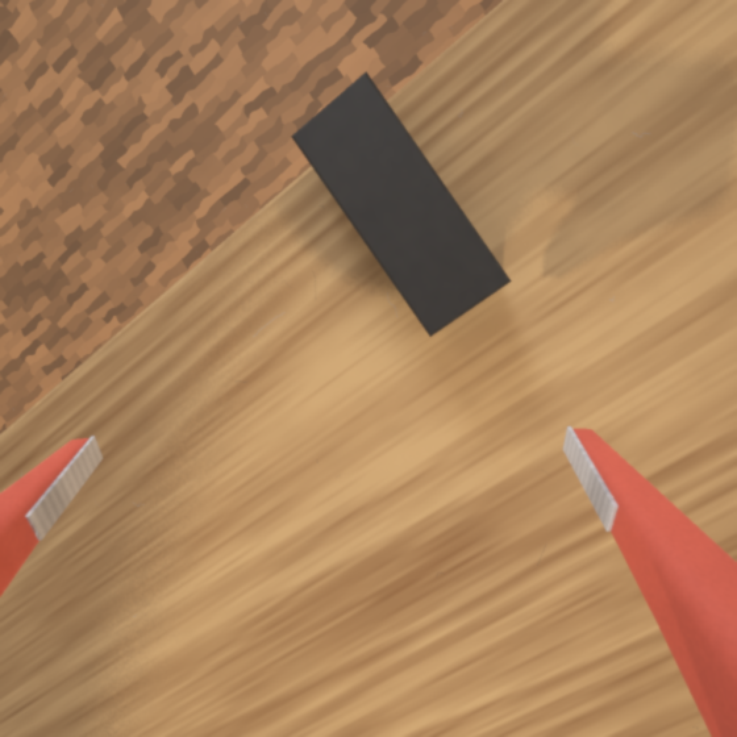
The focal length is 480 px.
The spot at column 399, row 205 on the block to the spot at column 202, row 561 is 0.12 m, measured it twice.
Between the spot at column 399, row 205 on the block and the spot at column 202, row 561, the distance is 0.12 m.
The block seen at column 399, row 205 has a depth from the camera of 0.103 m.
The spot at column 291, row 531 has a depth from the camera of 0.143 m.
